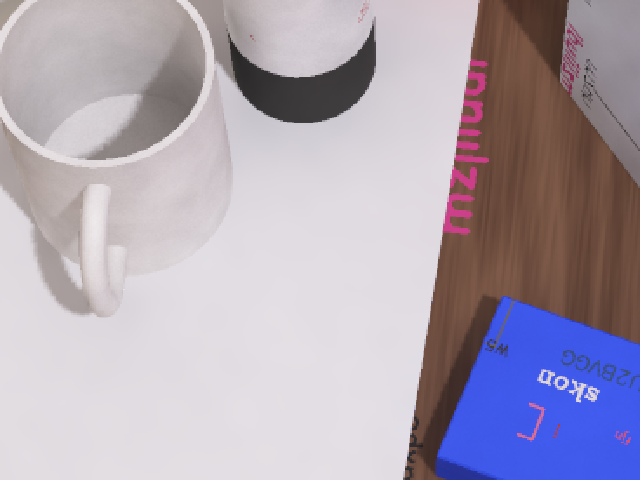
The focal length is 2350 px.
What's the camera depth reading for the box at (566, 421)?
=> 88.7 centimetres
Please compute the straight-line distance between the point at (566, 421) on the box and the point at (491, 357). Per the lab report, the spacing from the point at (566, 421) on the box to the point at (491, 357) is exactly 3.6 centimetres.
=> 3.6 centimetres
